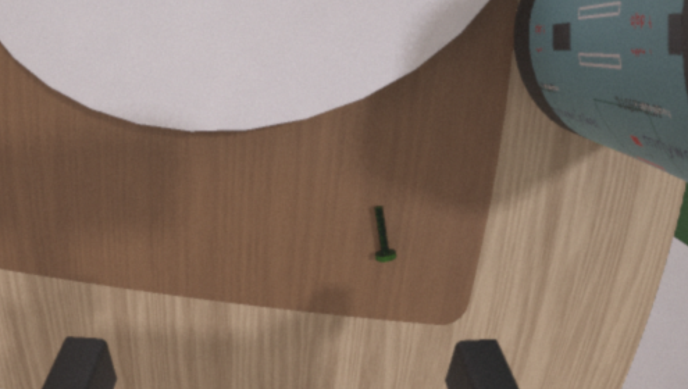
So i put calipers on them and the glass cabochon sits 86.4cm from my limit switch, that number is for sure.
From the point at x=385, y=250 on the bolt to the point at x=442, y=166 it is 3.3cm.
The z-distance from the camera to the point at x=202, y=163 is 16.4cm.
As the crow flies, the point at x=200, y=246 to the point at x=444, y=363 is 10.1cm.
